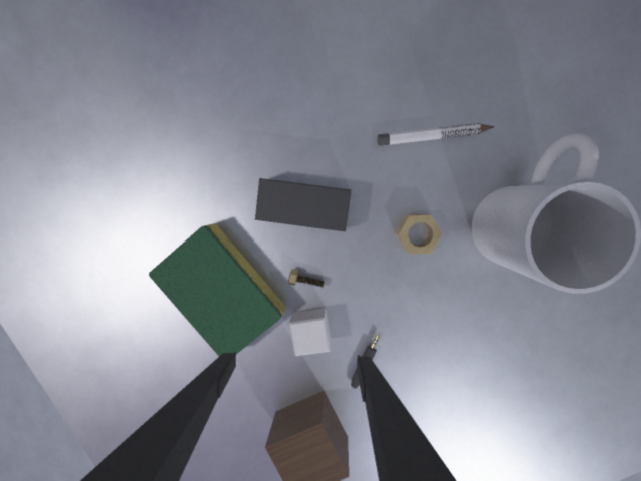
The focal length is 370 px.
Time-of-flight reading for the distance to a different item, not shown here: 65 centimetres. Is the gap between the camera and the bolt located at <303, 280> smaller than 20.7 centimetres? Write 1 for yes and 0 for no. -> 0
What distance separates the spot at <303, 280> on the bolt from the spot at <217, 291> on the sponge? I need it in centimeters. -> 7.4 centimetres
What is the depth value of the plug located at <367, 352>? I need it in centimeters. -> 33.6 centimetres
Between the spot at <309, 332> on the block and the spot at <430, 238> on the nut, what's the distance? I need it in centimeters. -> 12.9 centimetres
